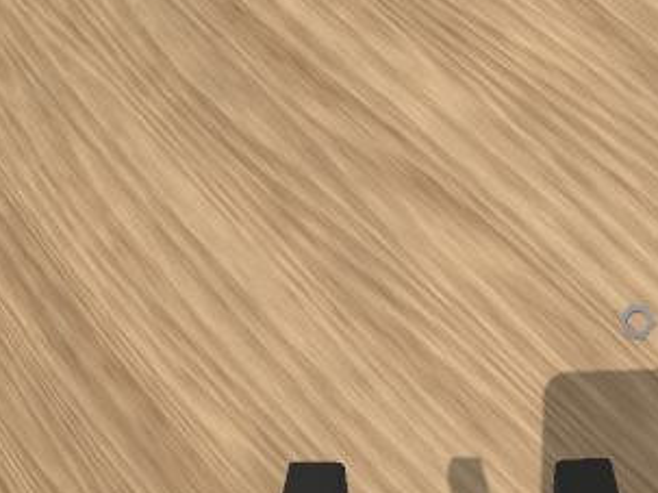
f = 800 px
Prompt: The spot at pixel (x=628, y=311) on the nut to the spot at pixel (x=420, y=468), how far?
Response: 8.4 centimeters

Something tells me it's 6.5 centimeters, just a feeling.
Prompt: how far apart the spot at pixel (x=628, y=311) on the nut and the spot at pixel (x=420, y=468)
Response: 8.4 centimeters

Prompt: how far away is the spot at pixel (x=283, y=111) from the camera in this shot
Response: 28.7 centimeters

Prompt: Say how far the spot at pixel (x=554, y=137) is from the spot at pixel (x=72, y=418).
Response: 21.6 centimeters

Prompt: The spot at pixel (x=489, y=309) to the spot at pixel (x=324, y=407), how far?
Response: 6.6 centimeters

